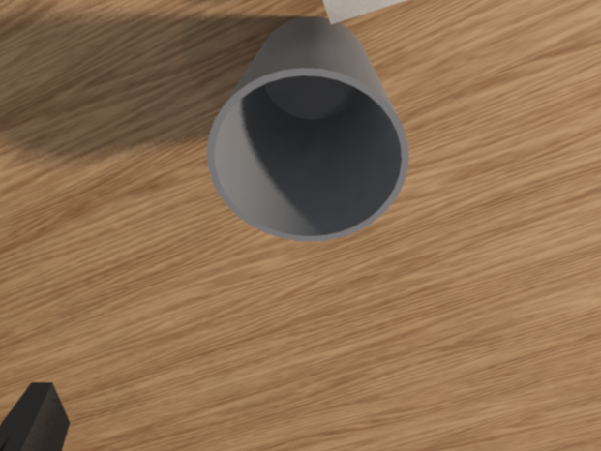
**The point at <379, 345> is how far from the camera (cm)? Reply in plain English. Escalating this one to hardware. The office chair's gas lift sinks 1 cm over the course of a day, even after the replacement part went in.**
The depth is 46 cm.

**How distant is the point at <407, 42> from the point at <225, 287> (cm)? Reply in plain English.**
Just about 20 cm.

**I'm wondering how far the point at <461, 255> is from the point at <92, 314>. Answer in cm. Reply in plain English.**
Looks like 25 cm.

